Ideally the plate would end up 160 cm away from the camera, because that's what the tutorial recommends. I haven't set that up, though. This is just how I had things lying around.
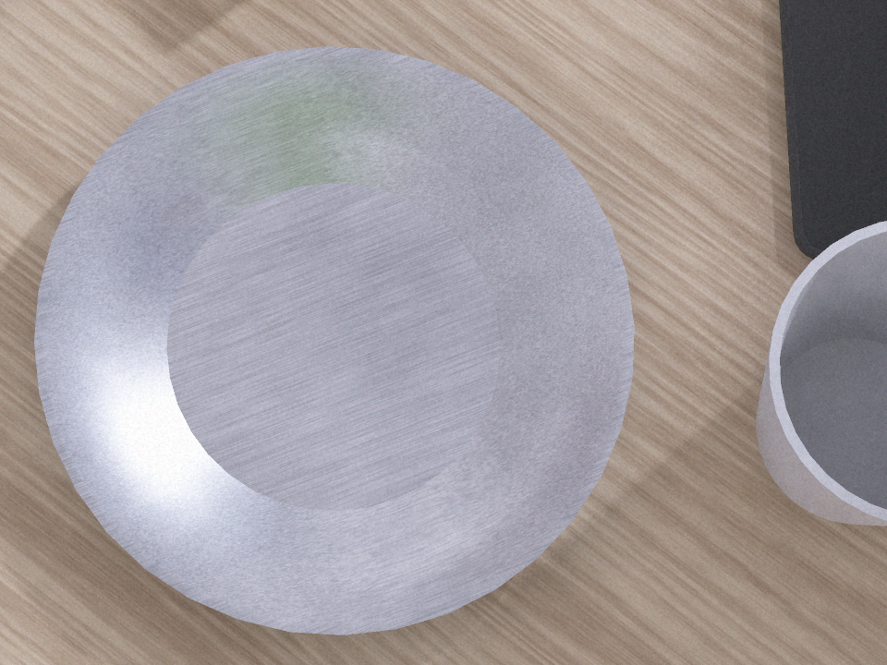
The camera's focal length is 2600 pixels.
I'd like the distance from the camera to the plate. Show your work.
Real span ≈ 18.6 cm
Endpoints: (68, 473), (600, 207)
Span in the image = √((600 − 68)² + (473 − 207)²) = 595 px
Distance = focal length × real span ÷ span in the image = 2600 × 18.6 ÷ 595 = 81.3 cm
